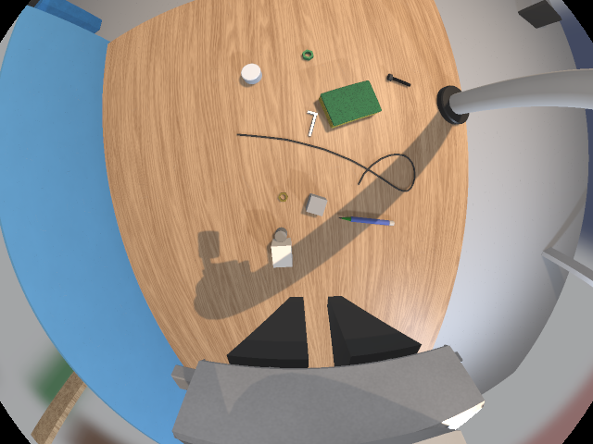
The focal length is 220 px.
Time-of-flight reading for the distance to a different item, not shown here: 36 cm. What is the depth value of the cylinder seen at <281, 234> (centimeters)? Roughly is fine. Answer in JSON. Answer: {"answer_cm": 40}
